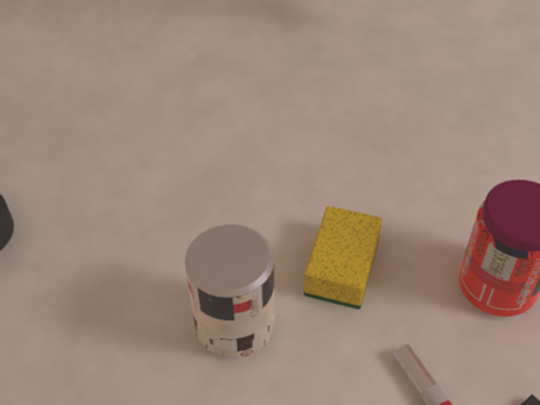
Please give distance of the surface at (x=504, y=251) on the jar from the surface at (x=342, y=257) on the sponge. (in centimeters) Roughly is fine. 15
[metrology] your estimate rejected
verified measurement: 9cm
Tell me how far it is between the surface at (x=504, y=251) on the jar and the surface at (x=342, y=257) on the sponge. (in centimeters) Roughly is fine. 9
